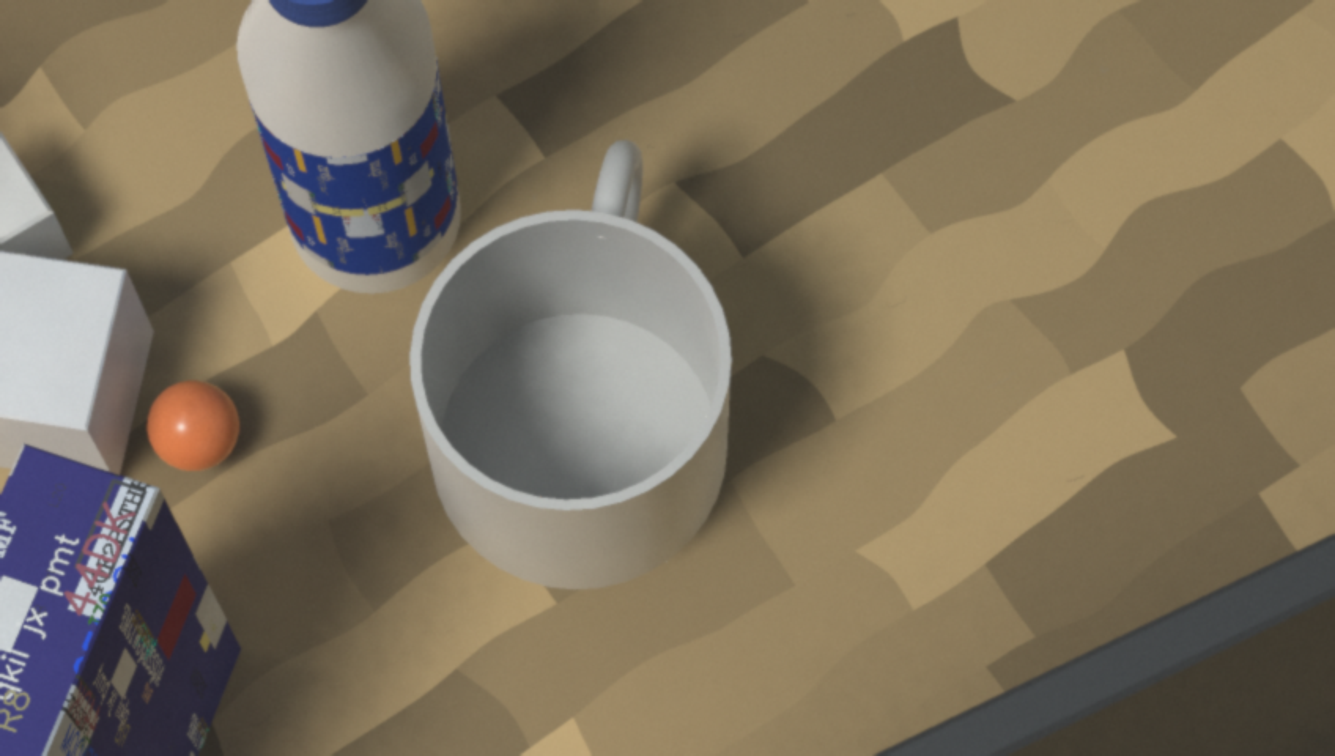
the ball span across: 2.6 centimeters.
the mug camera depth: 91.7 centimeters.
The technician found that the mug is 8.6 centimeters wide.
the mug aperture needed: 8.6 centimeters.
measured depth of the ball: 82 centimeters.
